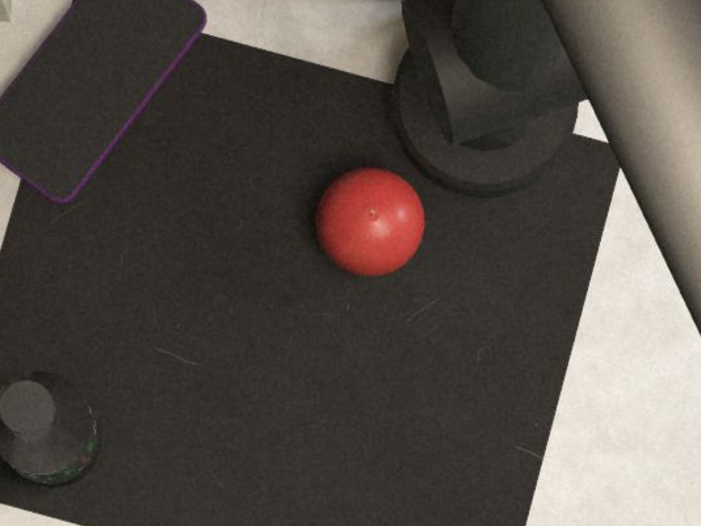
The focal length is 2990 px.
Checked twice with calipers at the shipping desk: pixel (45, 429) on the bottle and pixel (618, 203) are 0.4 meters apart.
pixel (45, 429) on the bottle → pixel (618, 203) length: 0.4 meters
